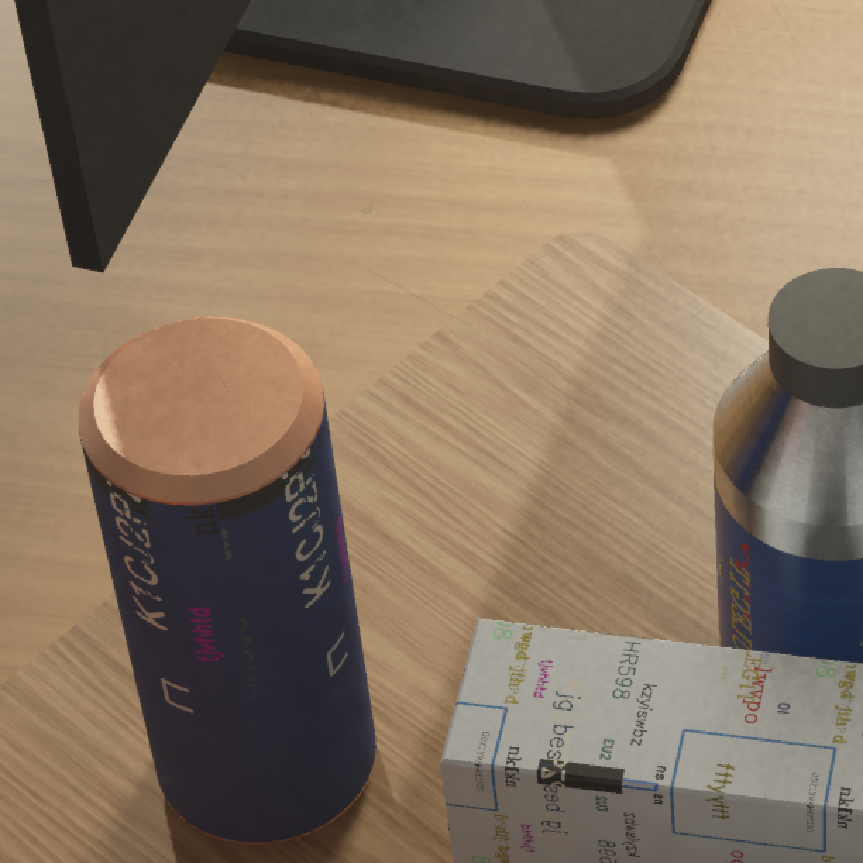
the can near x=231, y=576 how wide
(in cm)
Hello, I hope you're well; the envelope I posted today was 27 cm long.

5.2 cm

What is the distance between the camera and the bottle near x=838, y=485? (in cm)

It's about 84.6 cm away.

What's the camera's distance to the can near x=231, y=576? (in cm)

It's 82.4 cm away.

